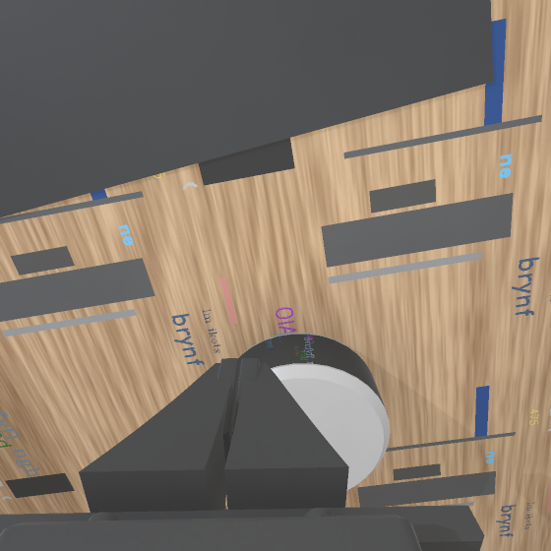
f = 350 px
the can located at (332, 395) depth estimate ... 15.6 centimetres
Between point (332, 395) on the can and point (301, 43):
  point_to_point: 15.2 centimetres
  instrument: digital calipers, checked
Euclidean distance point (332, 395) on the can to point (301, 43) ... 15.2 centimetres
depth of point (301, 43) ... 14.4 centimetres
